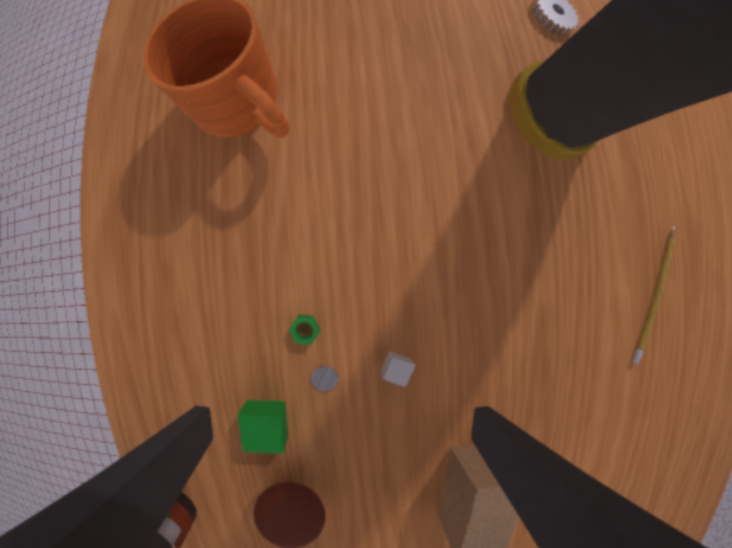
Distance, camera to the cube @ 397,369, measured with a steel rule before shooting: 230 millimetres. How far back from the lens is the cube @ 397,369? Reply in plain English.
It's 230 millimetres.

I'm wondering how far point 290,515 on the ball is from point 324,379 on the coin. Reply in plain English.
Straight line: 101 millimetres.

